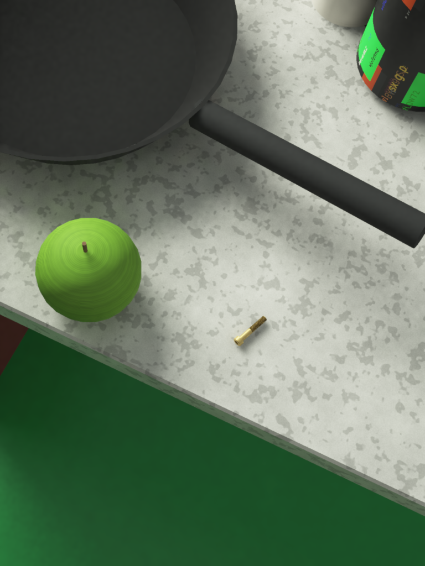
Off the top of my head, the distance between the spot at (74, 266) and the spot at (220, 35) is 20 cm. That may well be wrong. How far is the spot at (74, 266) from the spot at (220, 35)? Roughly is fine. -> 22 cm
